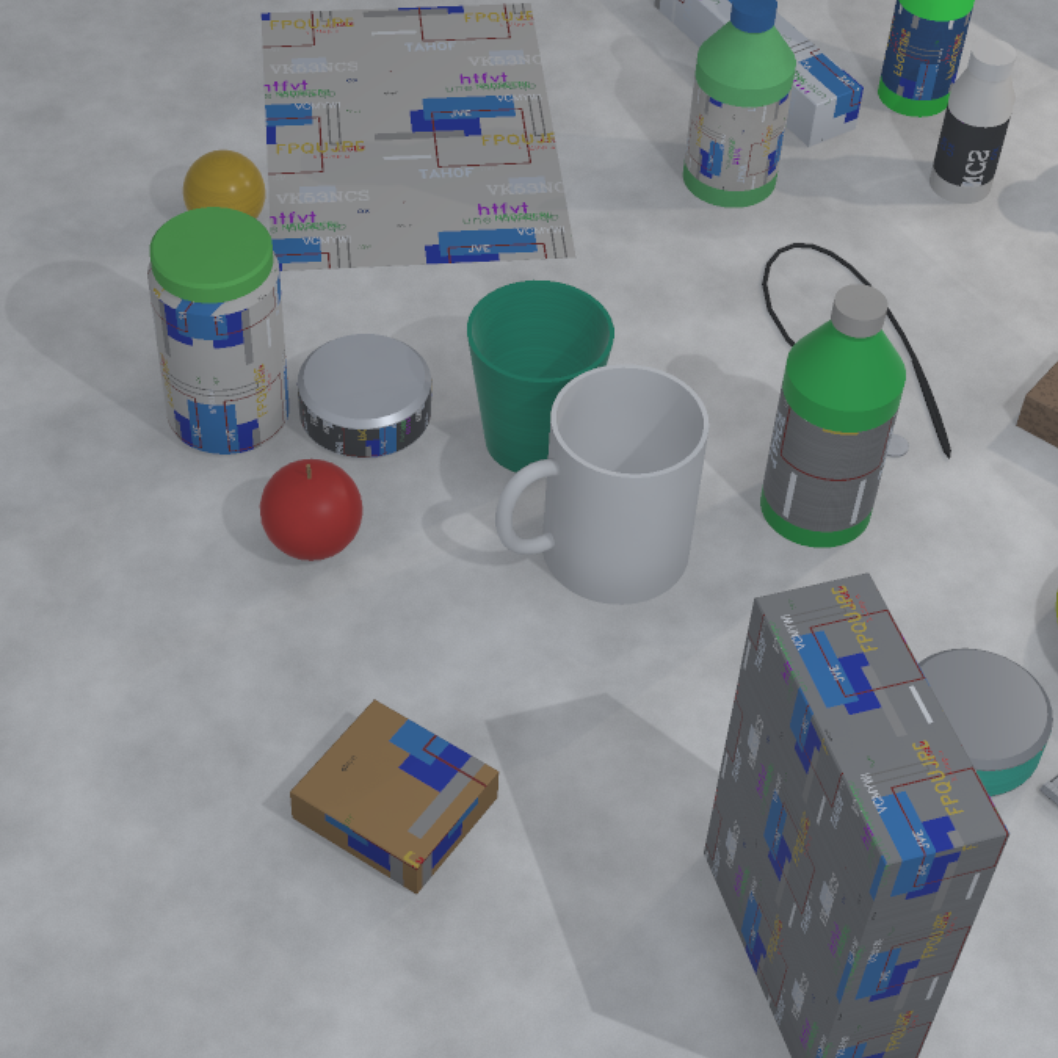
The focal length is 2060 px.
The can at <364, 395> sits 1.29 meters from the camera.
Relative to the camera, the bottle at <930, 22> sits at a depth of 1.47 meters.
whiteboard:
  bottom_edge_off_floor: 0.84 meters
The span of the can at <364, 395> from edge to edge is 0.08 meters.
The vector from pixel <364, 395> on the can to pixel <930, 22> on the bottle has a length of 0.52 meters.
